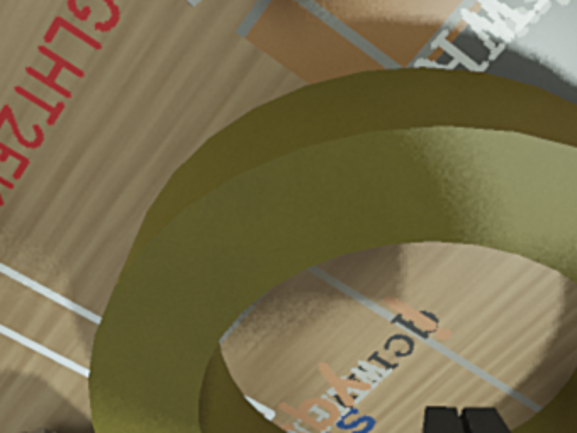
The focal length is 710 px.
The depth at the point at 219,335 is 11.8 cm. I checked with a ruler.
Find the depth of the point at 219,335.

11.8 cm

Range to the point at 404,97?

10.6 cm

